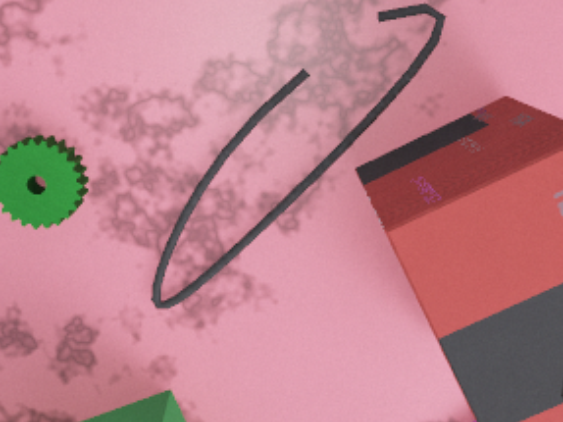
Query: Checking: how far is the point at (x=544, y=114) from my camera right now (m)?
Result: 0.246
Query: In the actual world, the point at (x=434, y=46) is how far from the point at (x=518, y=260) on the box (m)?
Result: 0.094
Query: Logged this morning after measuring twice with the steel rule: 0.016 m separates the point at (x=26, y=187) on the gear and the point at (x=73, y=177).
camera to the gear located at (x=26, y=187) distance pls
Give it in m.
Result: 0.278
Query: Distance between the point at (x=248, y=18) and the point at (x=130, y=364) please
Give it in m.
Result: 0.129
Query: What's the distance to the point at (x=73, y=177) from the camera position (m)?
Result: 0.277
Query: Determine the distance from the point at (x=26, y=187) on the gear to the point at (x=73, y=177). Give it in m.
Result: 0.016
